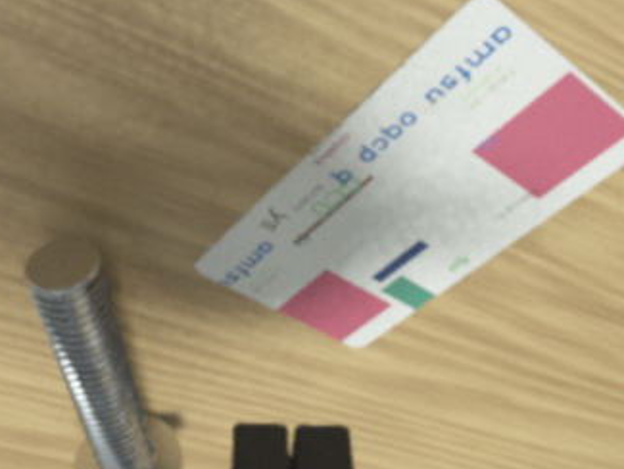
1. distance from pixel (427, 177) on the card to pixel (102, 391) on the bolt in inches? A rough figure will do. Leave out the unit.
3
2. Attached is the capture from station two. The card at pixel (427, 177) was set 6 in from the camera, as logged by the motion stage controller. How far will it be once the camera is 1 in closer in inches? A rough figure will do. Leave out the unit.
5
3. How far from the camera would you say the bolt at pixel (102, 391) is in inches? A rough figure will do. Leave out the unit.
6
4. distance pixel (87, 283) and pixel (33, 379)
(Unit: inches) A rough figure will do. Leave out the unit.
3
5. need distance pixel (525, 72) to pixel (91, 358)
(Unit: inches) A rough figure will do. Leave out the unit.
4
